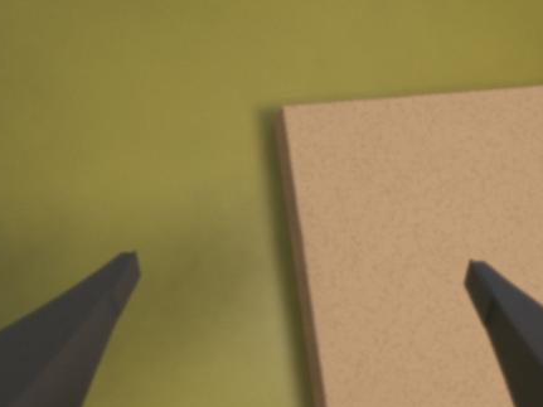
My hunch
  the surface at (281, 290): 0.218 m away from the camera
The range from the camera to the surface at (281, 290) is 0.213 m.
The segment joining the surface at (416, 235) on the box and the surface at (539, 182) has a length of 0.072 m.
